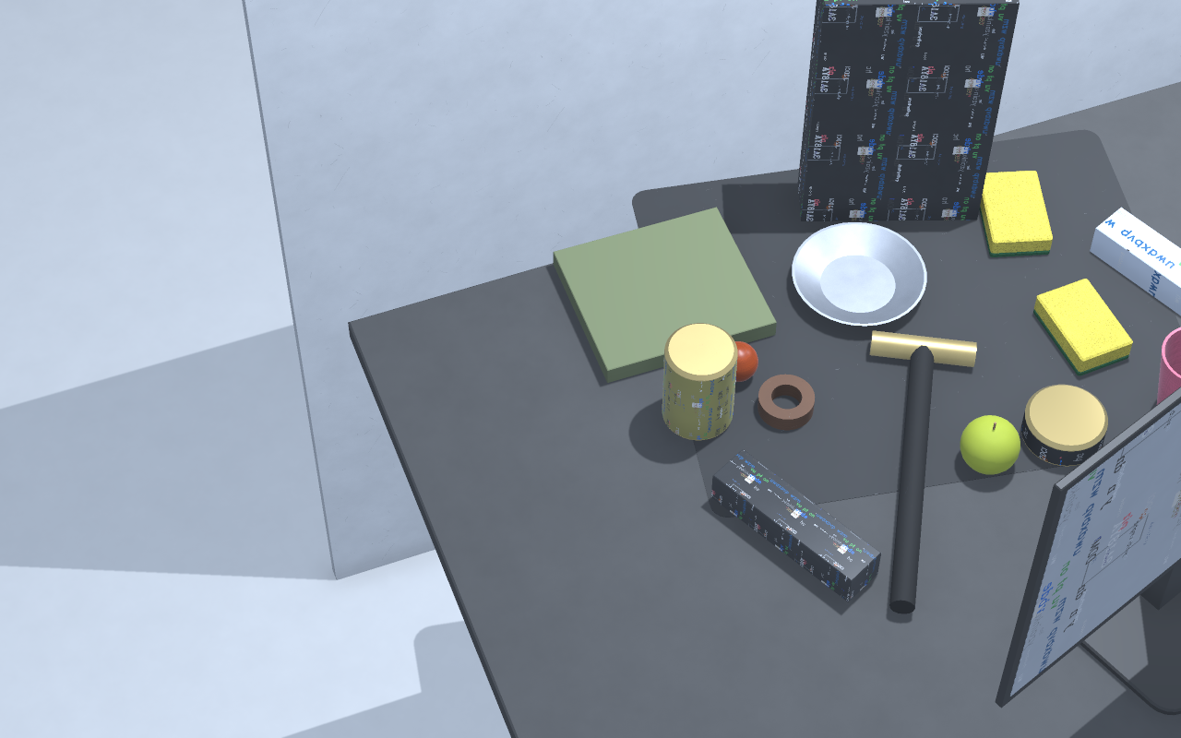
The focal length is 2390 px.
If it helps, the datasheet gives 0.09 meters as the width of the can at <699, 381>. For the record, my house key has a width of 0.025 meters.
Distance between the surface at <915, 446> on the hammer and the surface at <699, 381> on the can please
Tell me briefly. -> Straight line: 0.3 meters.
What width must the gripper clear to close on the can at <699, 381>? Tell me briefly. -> 0.09 meters
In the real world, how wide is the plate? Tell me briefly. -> 0.18 meters
